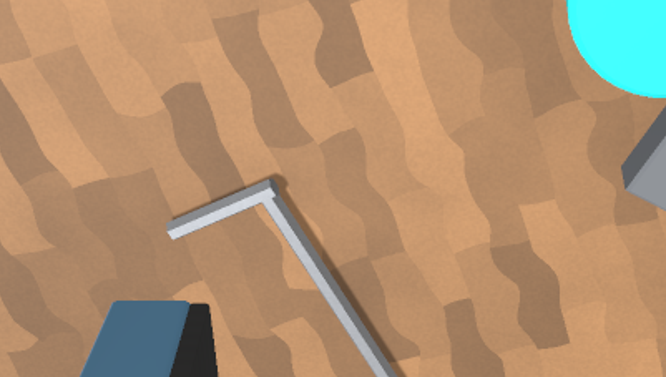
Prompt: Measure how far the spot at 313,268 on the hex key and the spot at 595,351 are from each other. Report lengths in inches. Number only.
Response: 2.5

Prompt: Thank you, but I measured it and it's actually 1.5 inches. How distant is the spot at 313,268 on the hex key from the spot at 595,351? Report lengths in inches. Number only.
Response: 1.5

